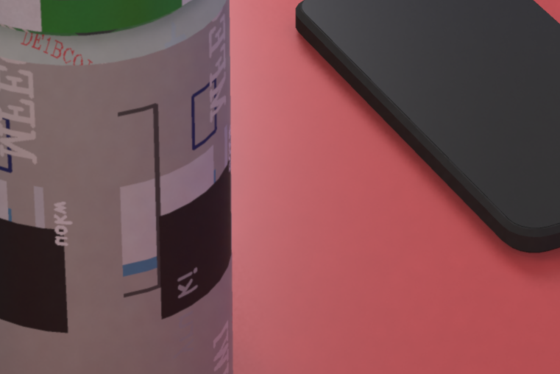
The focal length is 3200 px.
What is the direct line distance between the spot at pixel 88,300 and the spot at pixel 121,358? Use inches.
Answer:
0.8 inches
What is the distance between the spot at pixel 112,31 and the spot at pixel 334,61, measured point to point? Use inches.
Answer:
9.2 inches
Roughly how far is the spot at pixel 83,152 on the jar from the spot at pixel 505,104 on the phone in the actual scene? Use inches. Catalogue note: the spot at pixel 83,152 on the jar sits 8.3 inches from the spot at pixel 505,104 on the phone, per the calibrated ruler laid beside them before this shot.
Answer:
8.3 inches
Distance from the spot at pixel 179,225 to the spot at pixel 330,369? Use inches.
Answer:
3.3 inches
